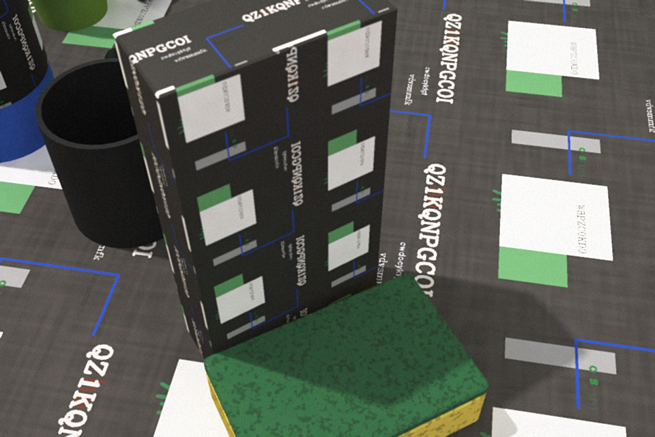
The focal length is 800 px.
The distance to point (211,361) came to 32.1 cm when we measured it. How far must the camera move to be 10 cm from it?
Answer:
22.1 cm
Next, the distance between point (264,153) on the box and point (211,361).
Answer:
10.3 cm
